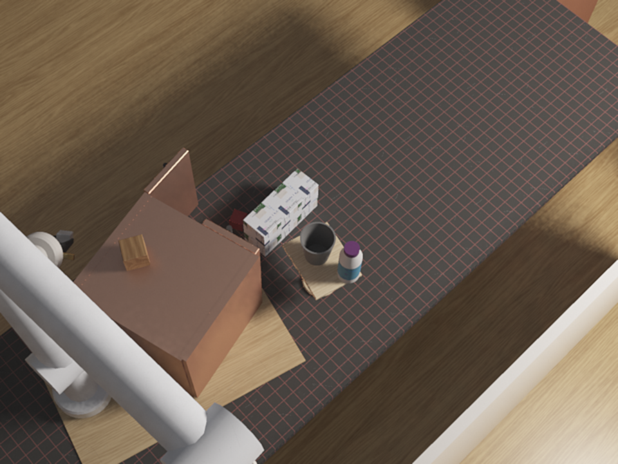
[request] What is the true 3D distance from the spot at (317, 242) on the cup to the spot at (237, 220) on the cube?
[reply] About 213 mm, straight-line.
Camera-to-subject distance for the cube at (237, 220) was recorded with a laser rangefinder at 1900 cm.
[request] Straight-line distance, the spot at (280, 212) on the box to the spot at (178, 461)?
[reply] Straight line: 873 mm.
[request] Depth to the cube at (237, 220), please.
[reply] 1900 cm can't be right. It looks like about 1919 mm.
